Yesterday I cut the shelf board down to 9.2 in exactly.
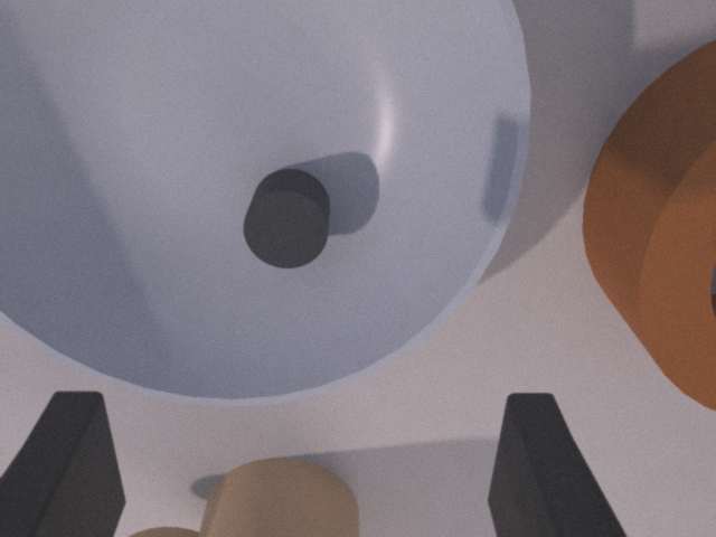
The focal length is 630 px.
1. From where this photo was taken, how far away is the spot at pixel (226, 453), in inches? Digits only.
10.4
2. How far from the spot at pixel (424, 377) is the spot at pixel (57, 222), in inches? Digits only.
5.6
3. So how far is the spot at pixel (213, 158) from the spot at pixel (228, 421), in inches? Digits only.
4.4
